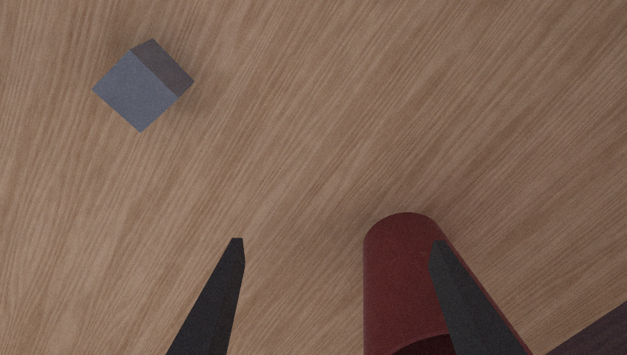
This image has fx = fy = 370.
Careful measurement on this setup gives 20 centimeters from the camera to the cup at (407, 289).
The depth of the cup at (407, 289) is 20 centimeters.
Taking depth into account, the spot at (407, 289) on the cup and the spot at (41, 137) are 25 centimeters apart.
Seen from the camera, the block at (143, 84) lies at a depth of 19 centimeters.
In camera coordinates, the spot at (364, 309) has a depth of 23 centimeters.
